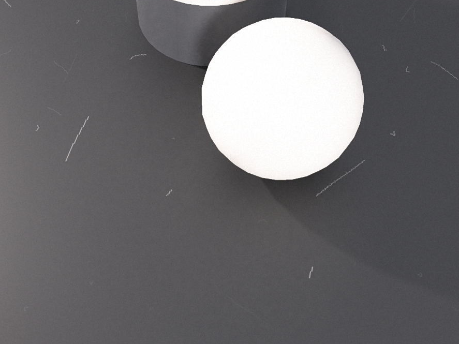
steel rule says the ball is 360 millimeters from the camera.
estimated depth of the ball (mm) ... 360
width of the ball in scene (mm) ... 80
